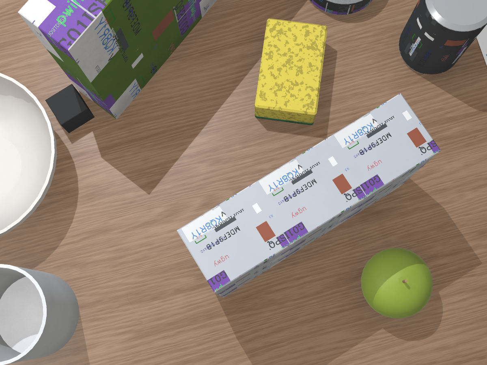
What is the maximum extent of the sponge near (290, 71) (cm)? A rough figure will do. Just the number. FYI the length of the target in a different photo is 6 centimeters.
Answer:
10
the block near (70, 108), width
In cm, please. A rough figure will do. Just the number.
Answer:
3
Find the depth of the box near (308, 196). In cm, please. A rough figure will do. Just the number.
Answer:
54
